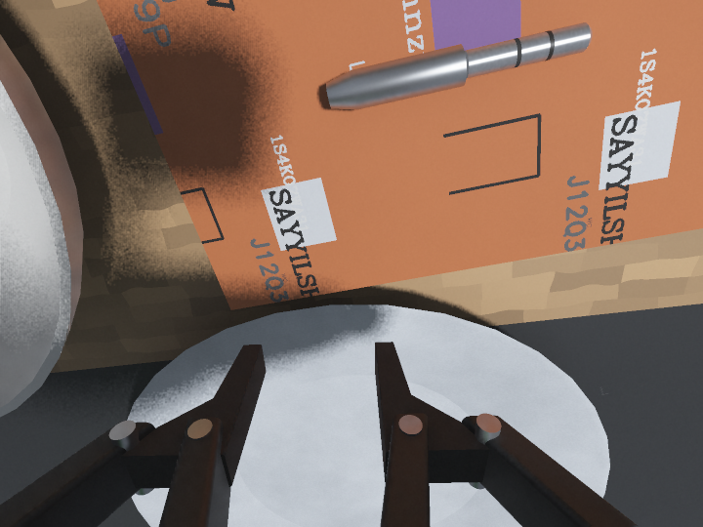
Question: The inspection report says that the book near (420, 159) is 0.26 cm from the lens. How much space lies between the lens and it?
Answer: I think there's been a mix-up: it looks like 10.6 cm, not 0.26 cm.

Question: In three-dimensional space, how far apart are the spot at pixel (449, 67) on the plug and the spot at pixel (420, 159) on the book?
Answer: ~2.6 cm

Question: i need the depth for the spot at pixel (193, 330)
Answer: Close to 16.7 cm.

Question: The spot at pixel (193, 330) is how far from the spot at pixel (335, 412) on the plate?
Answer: 8 cm or so.

